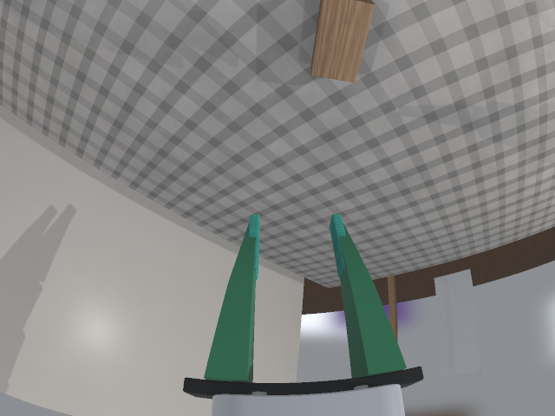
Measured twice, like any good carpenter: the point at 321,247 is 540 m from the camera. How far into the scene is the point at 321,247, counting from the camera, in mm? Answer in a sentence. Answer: I think there's been a mix-up: it looks like 537 mm, not 540 m.
